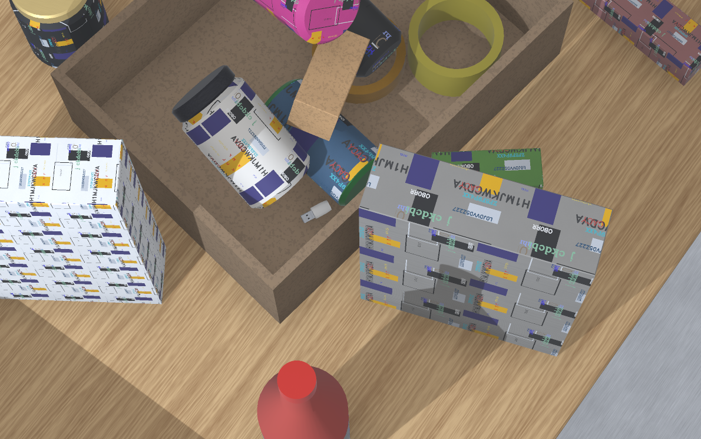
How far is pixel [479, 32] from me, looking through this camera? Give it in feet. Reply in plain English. Around 5.3 ft.
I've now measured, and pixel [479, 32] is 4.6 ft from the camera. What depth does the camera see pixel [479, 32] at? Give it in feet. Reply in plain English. It's 4.6 ft, as stated.
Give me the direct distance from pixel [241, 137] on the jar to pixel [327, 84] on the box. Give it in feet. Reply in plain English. 0.3 ft
